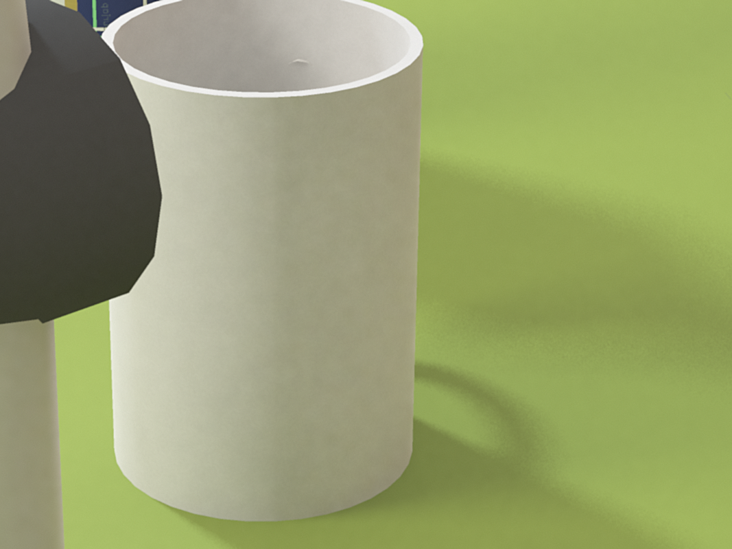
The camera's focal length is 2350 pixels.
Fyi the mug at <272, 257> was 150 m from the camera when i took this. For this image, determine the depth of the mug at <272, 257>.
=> That 150 m doesn't fit this picture. I'd estimate 0.558 m.
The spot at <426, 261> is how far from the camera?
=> 0.73 m
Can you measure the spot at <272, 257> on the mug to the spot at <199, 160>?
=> 0.029 m
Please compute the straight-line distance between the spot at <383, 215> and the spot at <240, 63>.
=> 0.073 m
